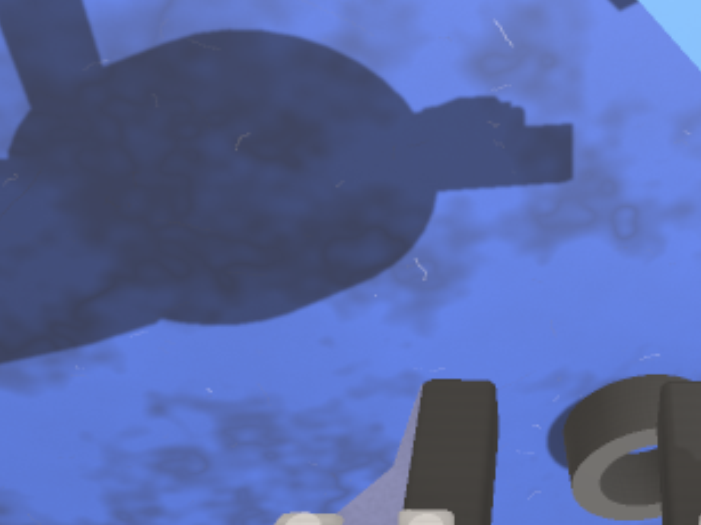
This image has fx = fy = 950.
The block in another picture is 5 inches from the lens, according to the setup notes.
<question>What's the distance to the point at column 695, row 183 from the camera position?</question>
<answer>The z-distance from the camera to the point at column 695, row 183 is 8.8 inches.</answer>
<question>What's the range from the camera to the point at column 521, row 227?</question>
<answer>Relative to the camera, the point at column 521, row 227 sits at a depth of 9.3 inches.</answer>
